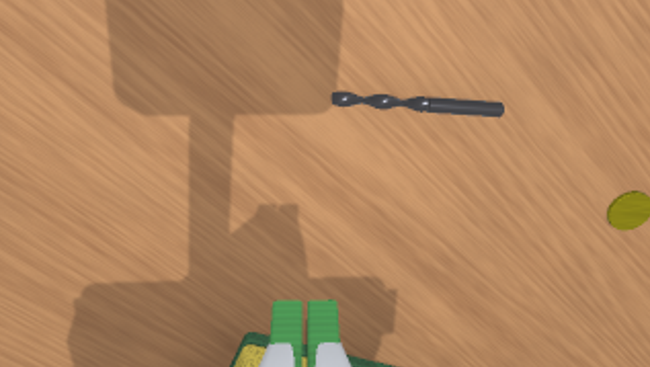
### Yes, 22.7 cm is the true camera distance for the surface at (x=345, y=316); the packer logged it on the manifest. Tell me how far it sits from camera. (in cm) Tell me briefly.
22.7 cm from the camera.

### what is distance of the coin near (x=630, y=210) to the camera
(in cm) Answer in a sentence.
The camera is 20.3 cm from the coin near (x=630, y=210).

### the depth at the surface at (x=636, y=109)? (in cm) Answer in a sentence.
The depth is 18.1 cm.

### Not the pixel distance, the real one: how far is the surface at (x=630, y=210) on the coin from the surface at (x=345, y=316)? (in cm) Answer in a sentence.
I get 12.9 cm.

